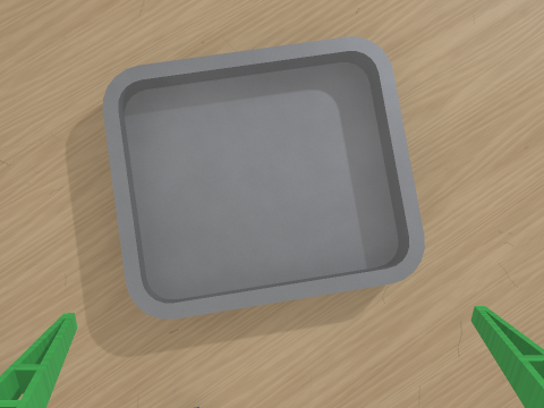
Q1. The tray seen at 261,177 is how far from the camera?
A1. 246 mm

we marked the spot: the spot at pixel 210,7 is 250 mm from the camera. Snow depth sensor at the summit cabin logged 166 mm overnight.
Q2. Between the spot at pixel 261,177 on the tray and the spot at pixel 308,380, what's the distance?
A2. 106 mm

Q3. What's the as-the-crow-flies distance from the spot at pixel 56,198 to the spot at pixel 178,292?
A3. 80 mm

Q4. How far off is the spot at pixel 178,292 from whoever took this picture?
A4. 232 mm

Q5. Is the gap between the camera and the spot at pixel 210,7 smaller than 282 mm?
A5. yes

